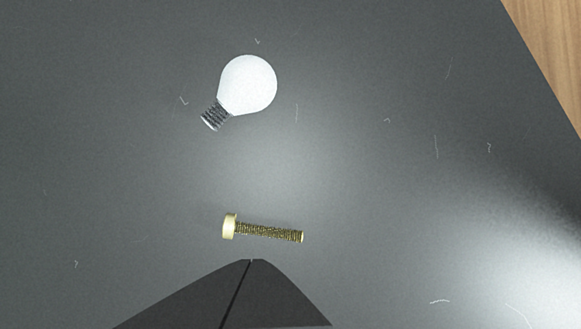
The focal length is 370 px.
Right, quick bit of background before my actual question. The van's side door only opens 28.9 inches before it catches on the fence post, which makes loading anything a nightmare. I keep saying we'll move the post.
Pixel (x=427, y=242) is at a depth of 9 inches.
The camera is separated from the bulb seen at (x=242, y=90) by 7.6 inches.
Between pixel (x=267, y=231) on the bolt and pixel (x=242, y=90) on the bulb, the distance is 3.3 inches.
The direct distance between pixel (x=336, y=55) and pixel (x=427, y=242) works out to 5.1 inches.
